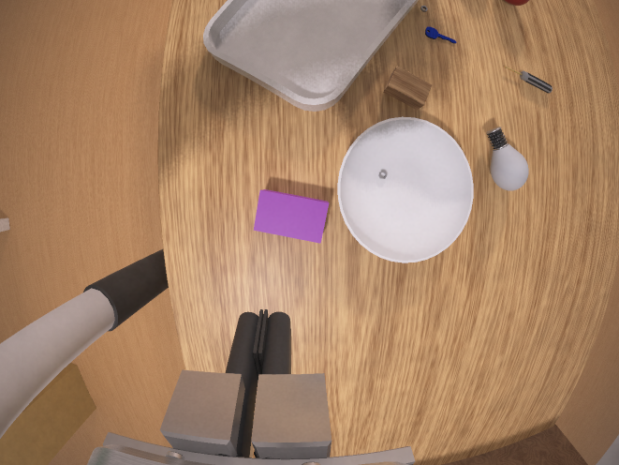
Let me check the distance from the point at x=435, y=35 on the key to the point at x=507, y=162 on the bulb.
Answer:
0.207m
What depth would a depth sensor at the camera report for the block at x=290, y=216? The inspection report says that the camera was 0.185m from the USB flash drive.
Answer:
The block at x=290, y=216 sits about 0.33m away.
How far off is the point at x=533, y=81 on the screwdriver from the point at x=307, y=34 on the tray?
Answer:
I'd say 0.358m.
